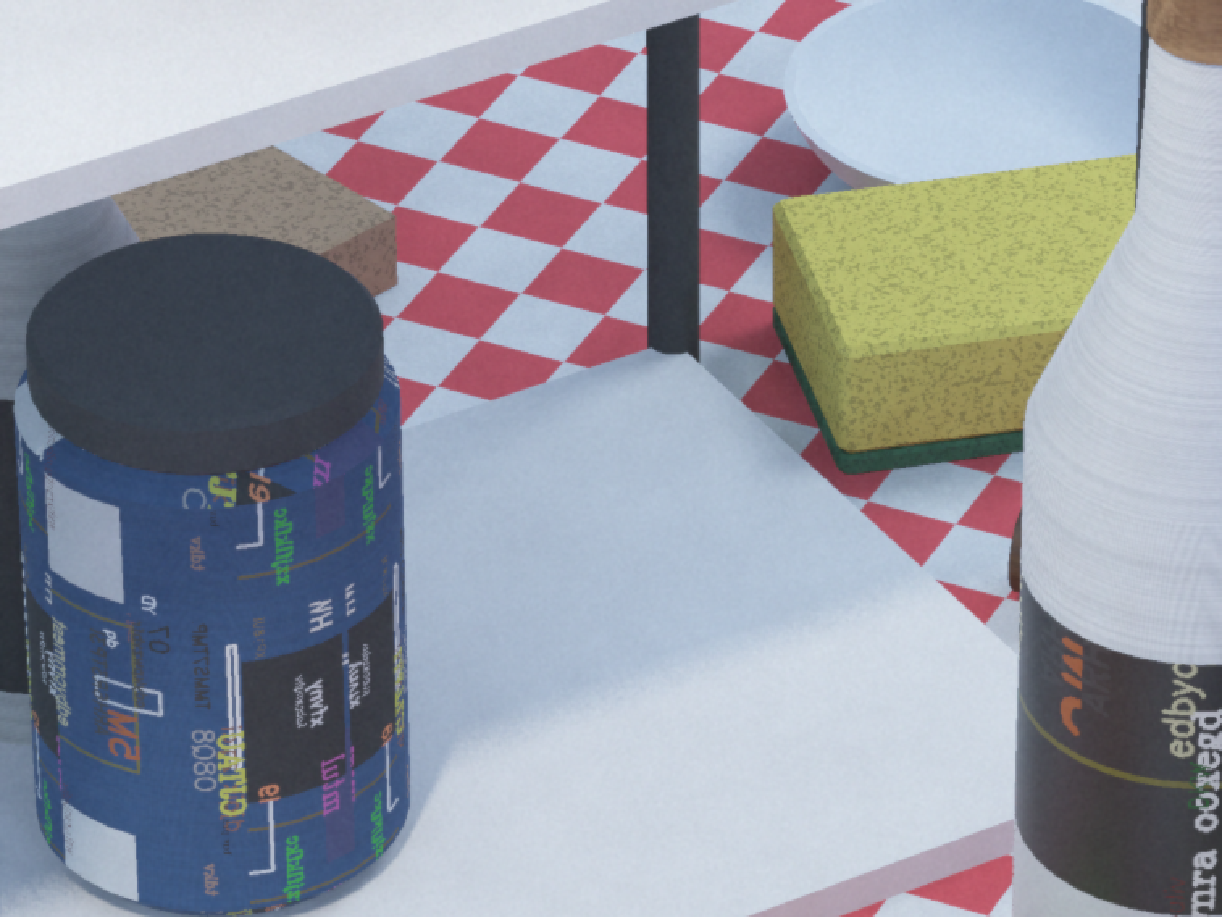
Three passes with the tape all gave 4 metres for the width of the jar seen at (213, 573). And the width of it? That 4 metres doesn't fit this picture. I'd estimate 0.09 metres.
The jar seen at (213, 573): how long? Around 0.15 metres long.
